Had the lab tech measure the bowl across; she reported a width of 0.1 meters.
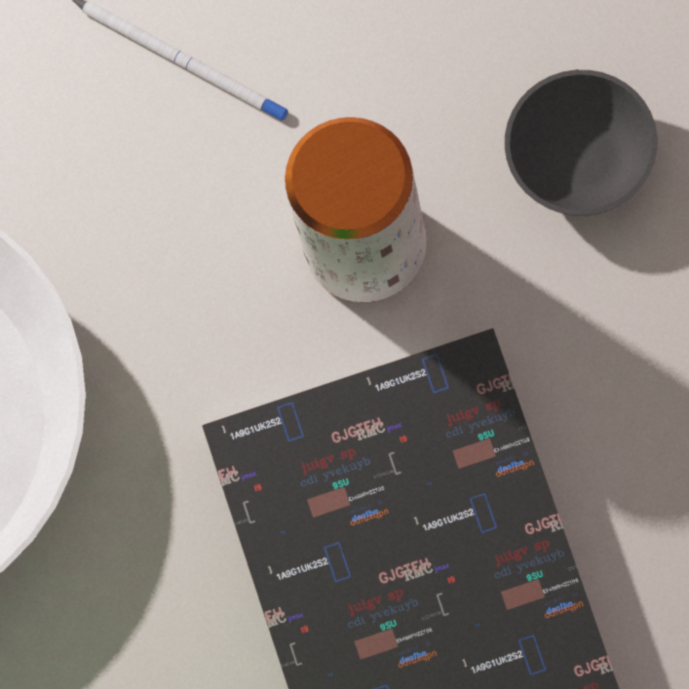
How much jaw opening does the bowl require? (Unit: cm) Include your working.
Real size = 10.0 cm, as given
There's nothing to calculate: the width is 10.0 cm.
